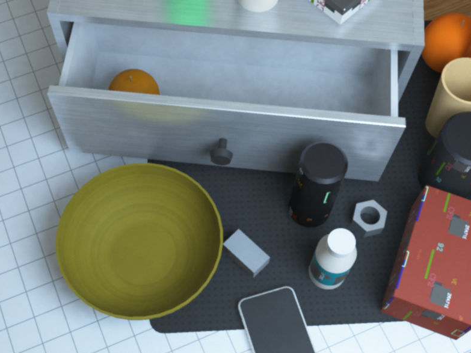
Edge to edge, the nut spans 0.039 meters.
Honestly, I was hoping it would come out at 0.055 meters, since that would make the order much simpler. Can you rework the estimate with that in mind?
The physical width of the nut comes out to 0.039 meters.
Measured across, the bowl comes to 0.194 meters.
